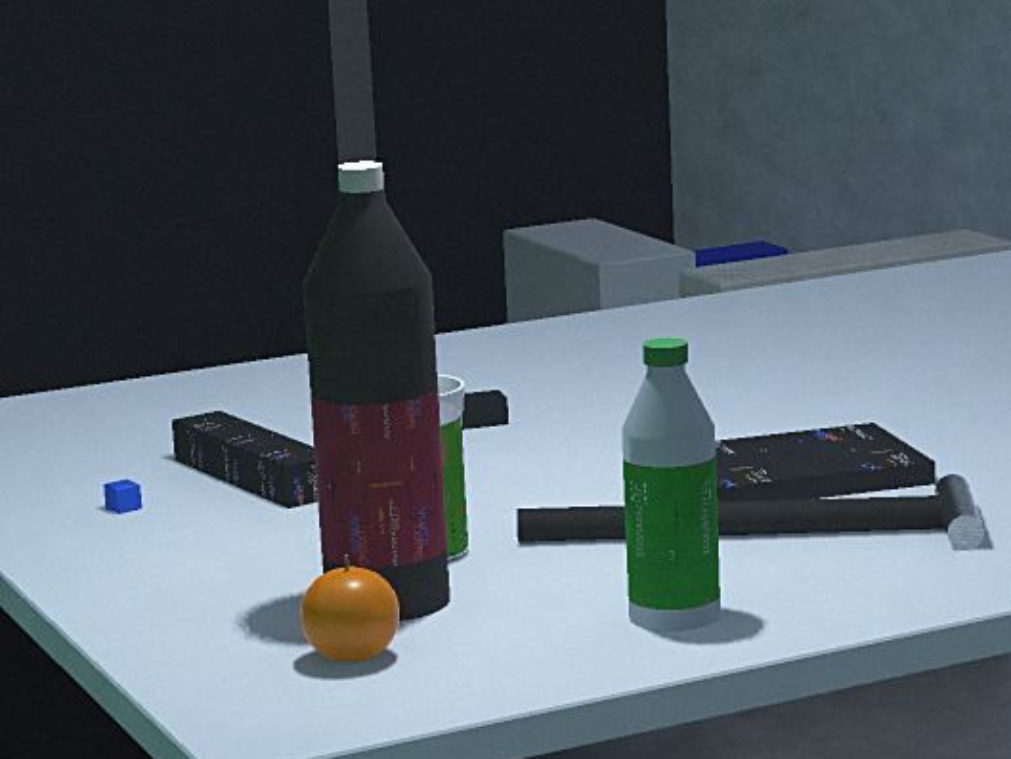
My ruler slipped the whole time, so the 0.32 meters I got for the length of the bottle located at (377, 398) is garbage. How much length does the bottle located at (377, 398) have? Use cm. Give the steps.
Depth: about 195.9 cm
Edge pixels: (358, 162), (387, 580)
Span in pixels = sqrt((387 - 358)^2 + (580 - 162)^2) = 419 px
Focal length: about 2880 px
Actual span = depth * span in pixels / focal length = 195.9 * 419 / 2880 = 28.5 cm
